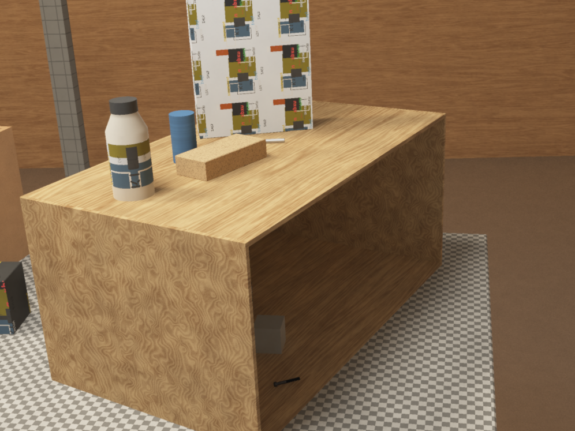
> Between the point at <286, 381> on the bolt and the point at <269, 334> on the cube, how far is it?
7.9 centimeters.
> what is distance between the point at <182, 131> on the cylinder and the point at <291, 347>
30.8 centimeters.
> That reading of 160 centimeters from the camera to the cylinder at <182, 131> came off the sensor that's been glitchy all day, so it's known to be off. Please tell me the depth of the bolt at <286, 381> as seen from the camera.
97.9 centimeters.
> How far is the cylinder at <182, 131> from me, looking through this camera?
100.9 centimeters.
